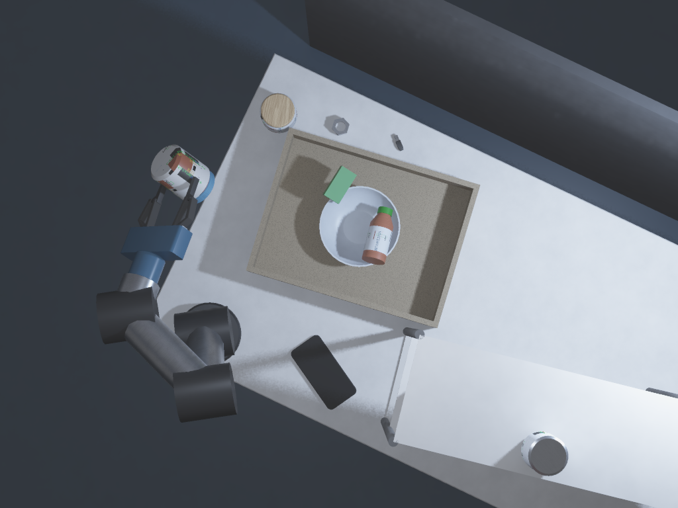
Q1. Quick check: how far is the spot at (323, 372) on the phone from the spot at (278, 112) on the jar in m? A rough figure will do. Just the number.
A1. 0.5

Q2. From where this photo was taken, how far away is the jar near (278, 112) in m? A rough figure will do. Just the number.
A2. 3.5

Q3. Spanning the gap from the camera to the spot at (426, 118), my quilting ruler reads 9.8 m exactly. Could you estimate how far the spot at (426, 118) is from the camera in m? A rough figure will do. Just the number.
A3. 9.8

